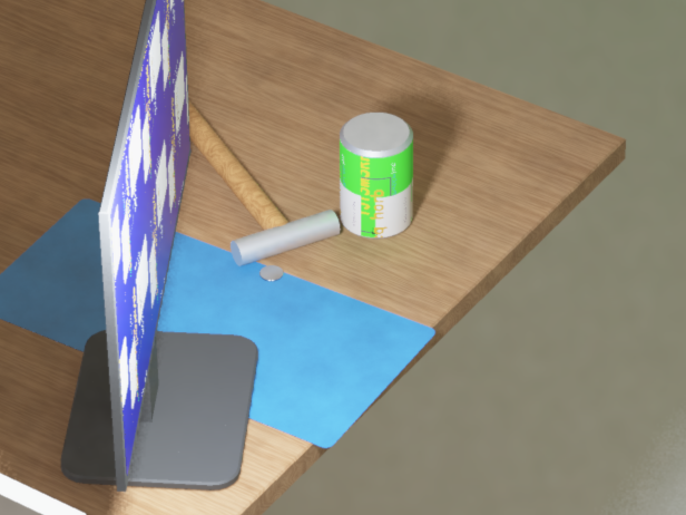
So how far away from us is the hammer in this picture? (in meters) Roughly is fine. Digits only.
3.6
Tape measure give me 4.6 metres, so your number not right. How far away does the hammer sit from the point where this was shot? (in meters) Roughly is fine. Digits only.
4.6
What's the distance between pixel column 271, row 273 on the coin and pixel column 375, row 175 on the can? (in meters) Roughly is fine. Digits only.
0.2
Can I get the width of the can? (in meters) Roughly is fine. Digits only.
0.1
